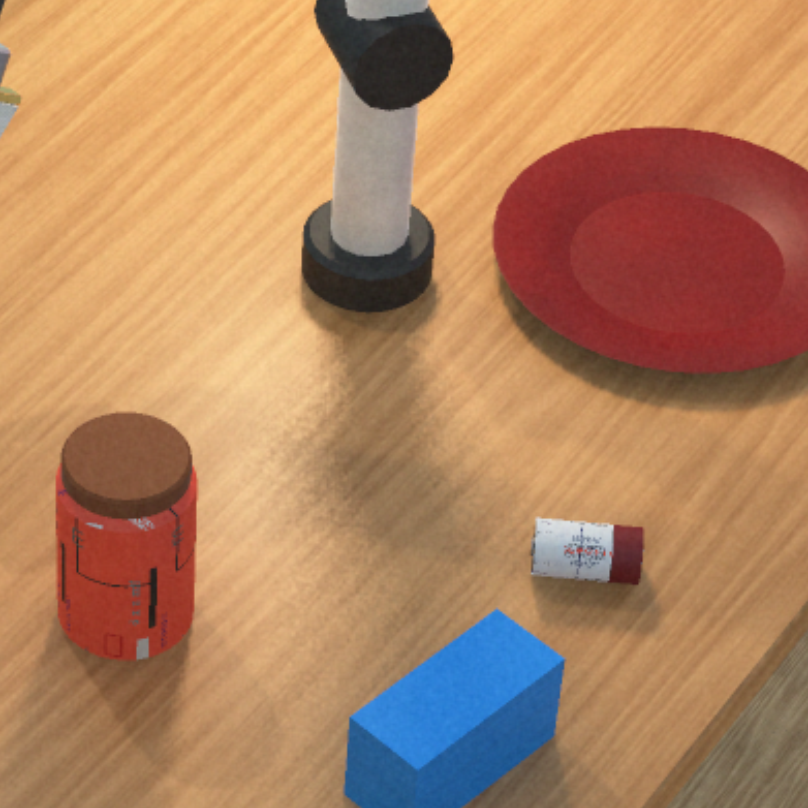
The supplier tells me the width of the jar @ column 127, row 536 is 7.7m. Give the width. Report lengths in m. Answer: Roughly 0.08m. The 7.7m figure must have the wrong number or unit.
